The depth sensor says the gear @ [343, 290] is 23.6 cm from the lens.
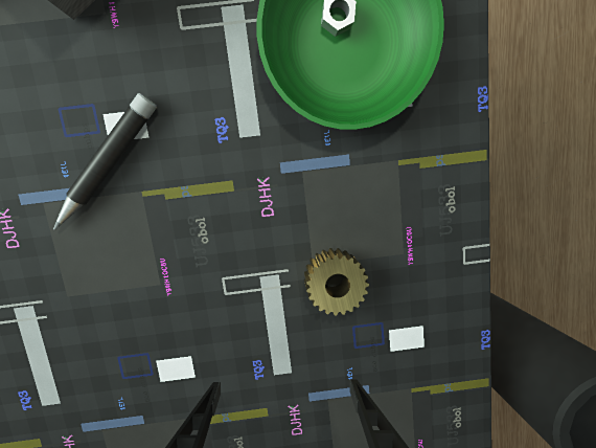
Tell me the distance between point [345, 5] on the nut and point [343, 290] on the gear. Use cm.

Roughly 18.9 cm

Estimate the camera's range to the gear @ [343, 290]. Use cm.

23.6 cm

